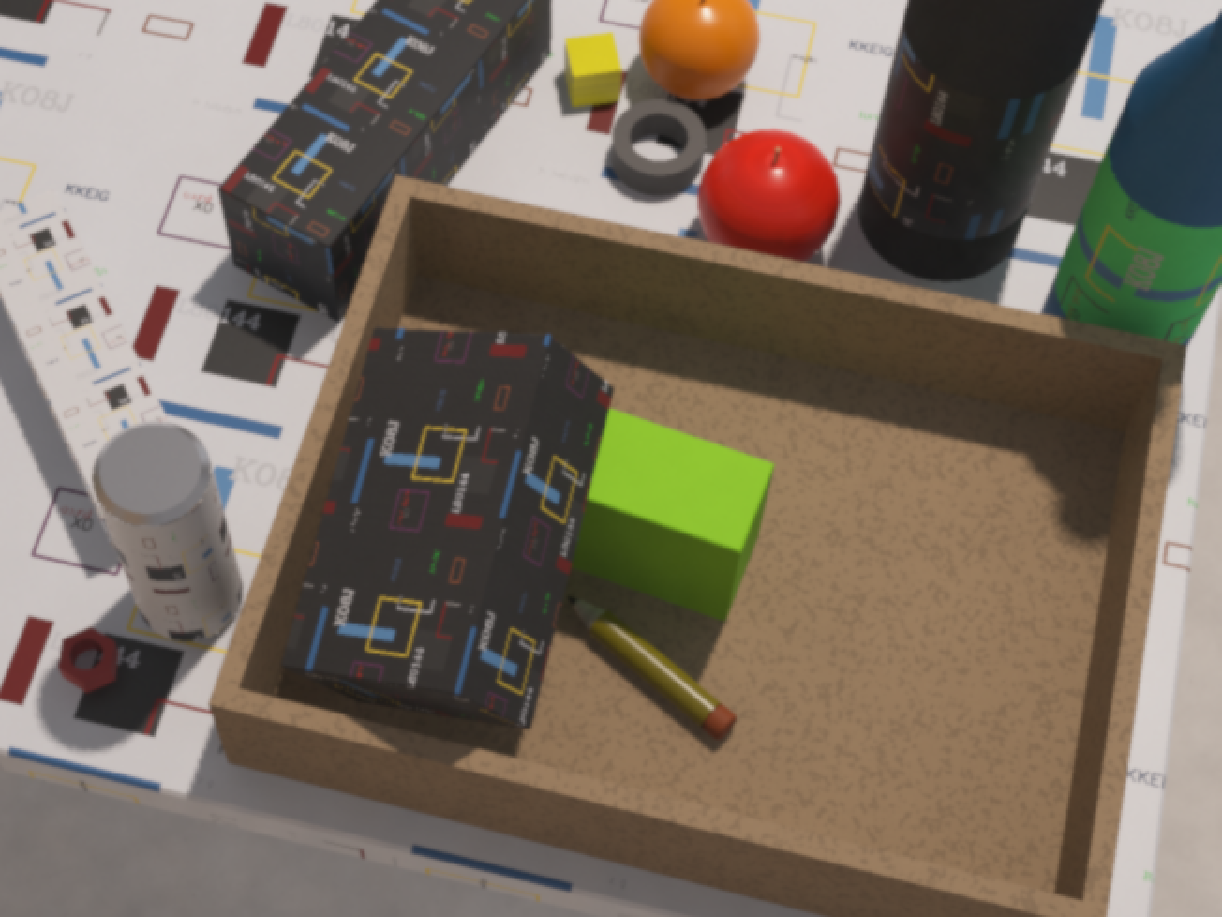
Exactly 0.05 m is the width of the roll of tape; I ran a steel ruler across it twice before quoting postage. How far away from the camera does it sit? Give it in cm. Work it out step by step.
True size ≈ 5.0 cm, as given
Edges: (611, 147), (703, 147)
Apparent size = 703 - 611 = 92 px
Focal length ≈ 2130 px
Distance from the camera = focal length × true size / apparent size = 2130 × 5.0 / 92 = 115.8 cm
